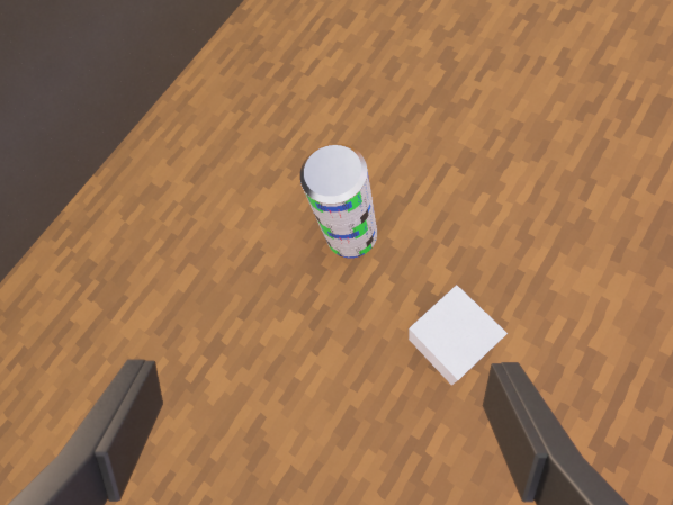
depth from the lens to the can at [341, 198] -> The camera is 34.3 cm from the can at [341, 198].
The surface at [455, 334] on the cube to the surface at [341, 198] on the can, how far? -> 14.5 cm
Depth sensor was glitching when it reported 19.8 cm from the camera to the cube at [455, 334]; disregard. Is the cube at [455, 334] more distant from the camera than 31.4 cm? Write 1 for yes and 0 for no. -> 1
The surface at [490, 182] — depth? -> I'd say 47.3 cm.
